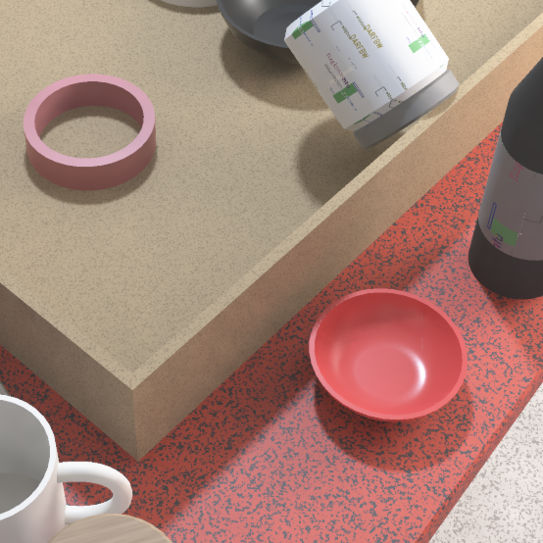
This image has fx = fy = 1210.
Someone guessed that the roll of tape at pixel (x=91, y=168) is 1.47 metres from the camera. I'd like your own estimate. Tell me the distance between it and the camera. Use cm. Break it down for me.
Actual span ≈ 9.0 cm
Edge pixels: (24, 132), (155, 132)
Span in the image = 155 - 24 = 131 px
Depth = focal length · actual span / span in the image = 1210 · 9.0 / 131 = 83.1 cm
